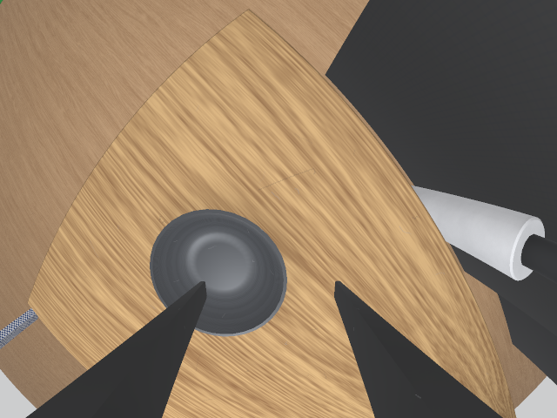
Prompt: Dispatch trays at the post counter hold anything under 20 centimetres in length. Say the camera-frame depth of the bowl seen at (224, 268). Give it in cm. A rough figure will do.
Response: 23

